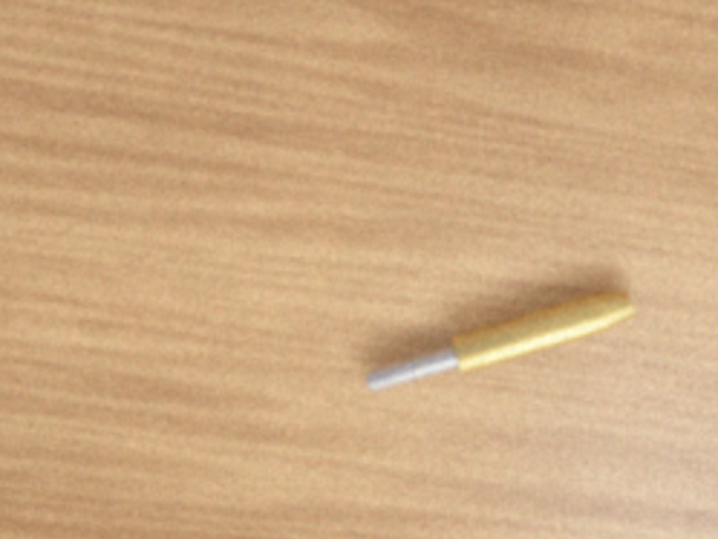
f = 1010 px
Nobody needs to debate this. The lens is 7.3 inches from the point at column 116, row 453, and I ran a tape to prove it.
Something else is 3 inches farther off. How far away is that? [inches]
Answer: 10.3
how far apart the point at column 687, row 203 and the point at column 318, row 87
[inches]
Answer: 2.4
